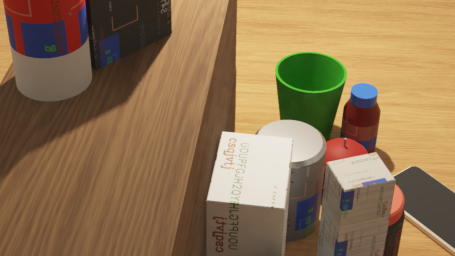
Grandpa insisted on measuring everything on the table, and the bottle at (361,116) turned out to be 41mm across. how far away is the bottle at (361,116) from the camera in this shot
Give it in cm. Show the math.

True size = 4.1 cm, as given
Edges: (343, 115), (379, 120)
Apparent size = sqrt((379 - 343)^2 + (120 - 115)^2) = 36 px
Focal length ≈ 880 px
Depth = focal length * true size / apparent size = 880 * 4.1 / 36 = 100.2 cm
